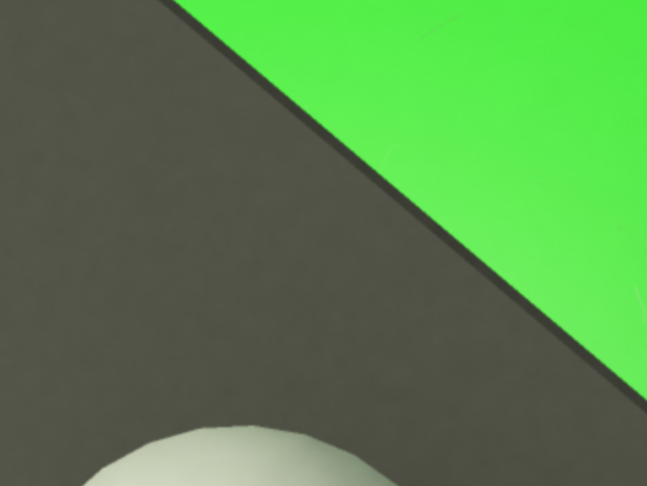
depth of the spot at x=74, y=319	45 cm
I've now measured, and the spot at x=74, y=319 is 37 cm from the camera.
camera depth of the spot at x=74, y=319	37 cm
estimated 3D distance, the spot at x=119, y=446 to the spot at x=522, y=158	80 cm
